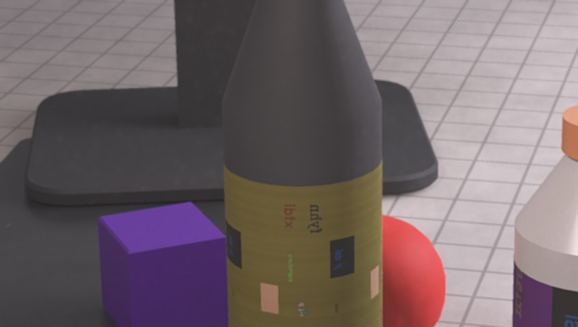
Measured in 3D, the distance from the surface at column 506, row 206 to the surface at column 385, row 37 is 0.31 m.
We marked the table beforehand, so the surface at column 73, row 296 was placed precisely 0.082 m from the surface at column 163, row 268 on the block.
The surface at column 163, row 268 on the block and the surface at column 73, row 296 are 0.082 m apart.
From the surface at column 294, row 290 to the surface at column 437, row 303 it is 0.121 m.
